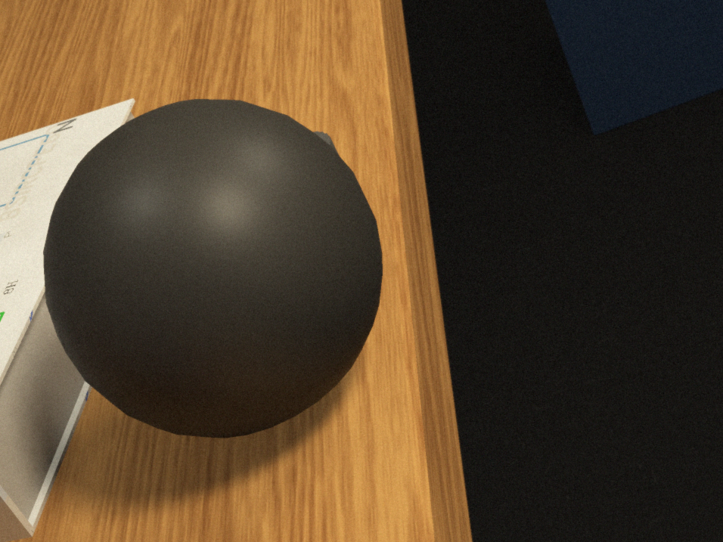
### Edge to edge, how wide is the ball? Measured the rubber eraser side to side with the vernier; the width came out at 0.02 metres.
0.06 metres

